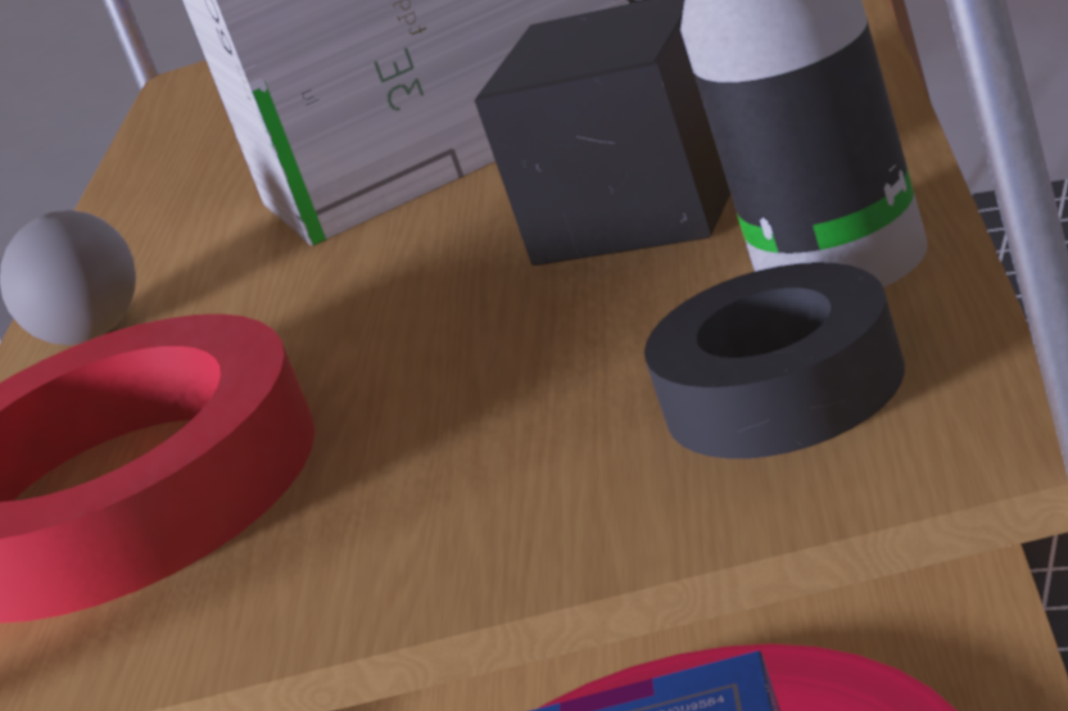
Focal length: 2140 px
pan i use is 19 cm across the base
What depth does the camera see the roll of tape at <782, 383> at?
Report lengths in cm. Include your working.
True span: about 5.6 cm
Opposite edges: (656, 394), (893, 327)
Span in pixels = sqrt((893 - 656)^2 + (394 - 327)^2) = 246 px
Distance = focal length * true span / span in pixels = 2140 * 5.6 / 246 = 48.7 cm
